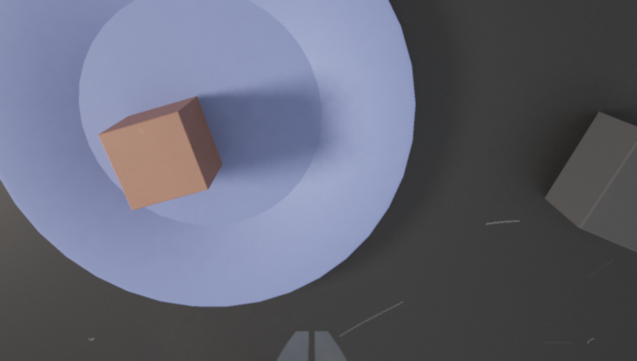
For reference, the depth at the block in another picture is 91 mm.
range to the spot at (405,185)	294 mm
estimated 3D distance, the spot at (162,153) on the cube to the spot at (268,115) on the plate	64 mm
